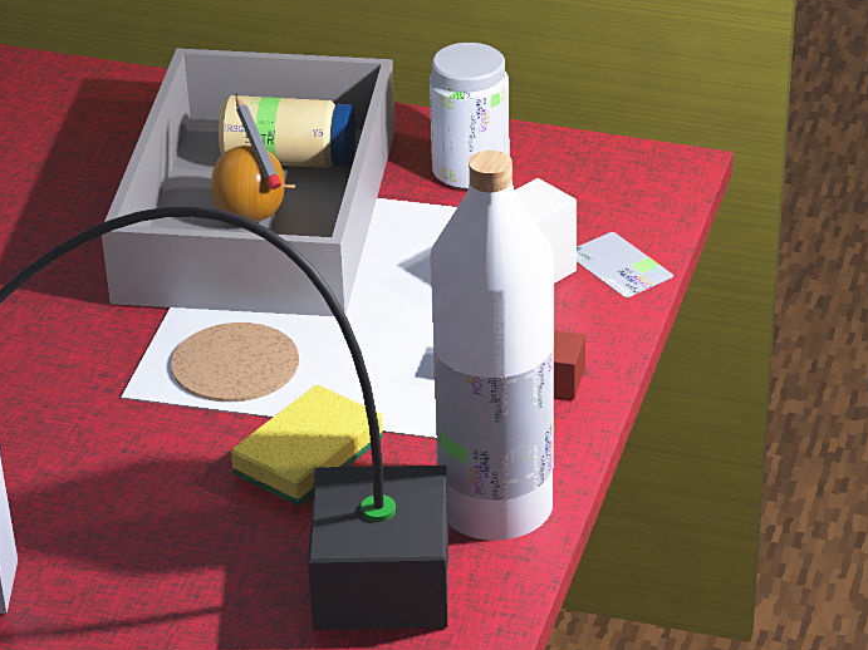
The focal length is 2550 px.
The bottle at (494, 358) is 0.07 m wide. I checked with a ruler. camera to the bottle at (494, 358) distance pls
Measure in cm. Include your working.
Actual size ≈ 7.0 cm (given)
Opposite edges: (433, 345), (553, 345)
Apparent size = 553 - 433 = 120 px
Depth = focal length · actual size / apparent size = 2550 · 7.0 / 120 = 148.8 cm
